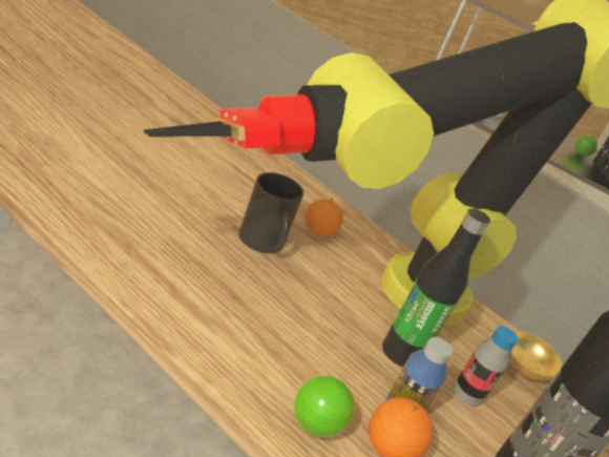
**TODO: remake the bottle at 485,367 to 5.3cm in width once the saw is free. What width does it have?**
4.4cm

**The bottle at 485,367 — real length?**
11.7cm

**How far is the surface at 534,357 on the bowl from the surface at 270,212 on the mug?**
44.7cm

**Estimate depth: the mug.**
96.2cm

